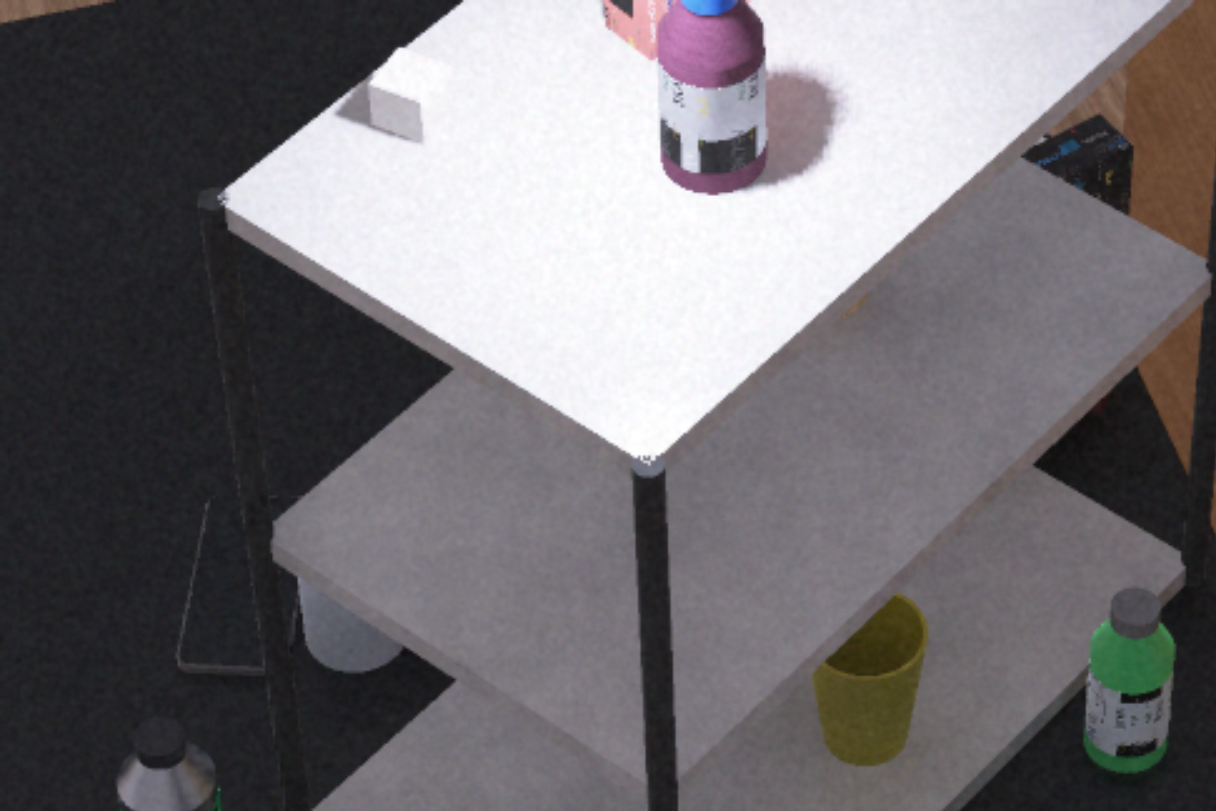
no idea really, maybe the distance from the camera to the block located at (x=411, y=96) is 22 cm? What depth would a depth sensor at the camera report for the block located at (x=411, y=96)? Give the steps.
True size ~ 4.8 cm
Endpoints: (370, 80), (452, 110)
Size in pixels = sqrt((452 - 370)**2 + (110 - 80)**2) = 87 px
Focal length ~ 4690 px
Depth = focal length * true size / size in pixels = 4690 * 4.8 / 87 = 258.8 cm
